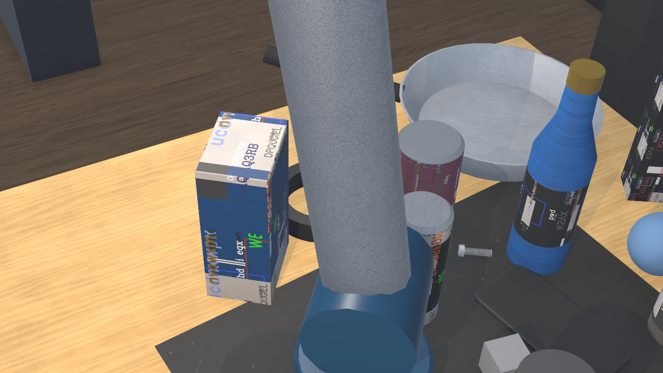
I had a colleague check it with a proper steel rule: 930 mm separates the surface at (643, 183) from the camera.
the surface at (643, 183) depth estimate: 930 mm
